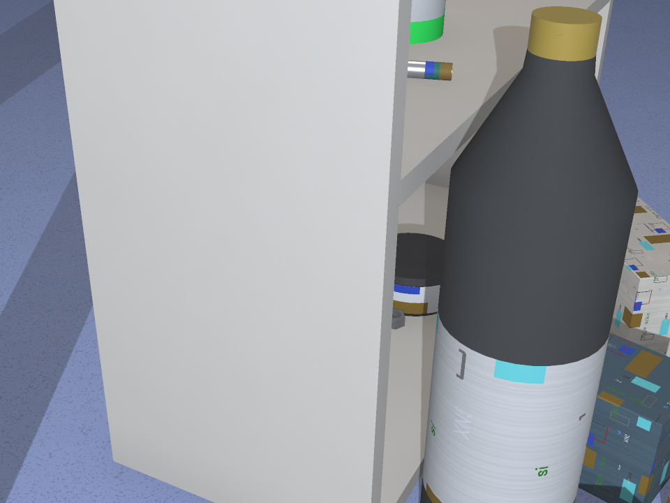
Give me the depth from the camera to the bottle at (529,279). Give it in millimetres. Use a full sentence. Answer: The bottle at (529,279) has a depth from the camera of 408 millimeters.
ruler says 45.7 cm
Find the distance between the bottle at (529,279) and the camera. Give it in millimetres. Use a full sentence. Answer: The distance between the lens and the bottle at (529,279) is 457 millimeters.
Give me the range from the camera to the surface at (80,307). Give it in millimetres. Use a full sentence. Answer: The distance between the lens and the surface at (80,307) is 839 millimeters.
